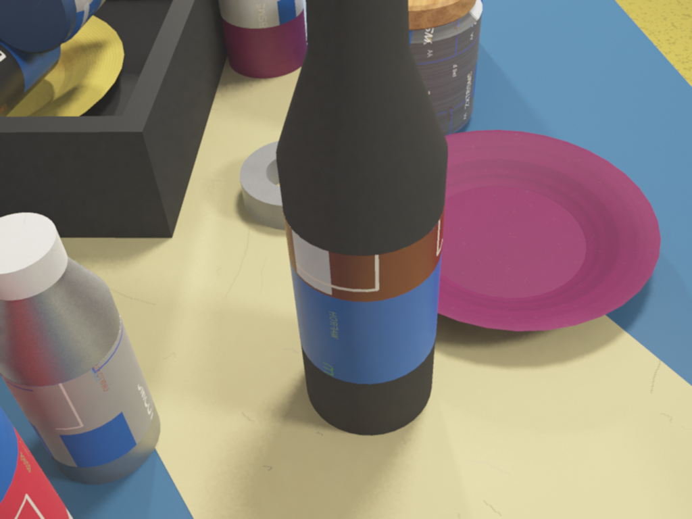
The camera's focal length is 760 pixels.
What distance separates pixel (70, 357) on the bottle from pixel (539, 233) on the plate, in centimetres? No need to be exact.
I'd say 26 cm.
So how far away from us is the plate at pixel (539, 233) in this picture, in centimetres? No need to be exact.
42 cm, roughly.
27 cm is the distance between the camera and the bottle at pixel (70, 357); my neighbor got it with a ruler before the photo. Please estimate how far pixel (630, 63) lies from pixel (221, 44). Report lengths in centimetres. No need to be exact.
Straight line: 29 cm.
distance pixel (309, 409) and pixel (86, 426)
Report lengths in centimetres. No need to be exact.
Straight line: 10 cm.
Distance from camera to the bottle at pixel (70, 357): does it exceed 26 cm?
yes
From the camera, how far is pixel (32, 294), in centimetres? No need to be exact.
26 cm from the camera.
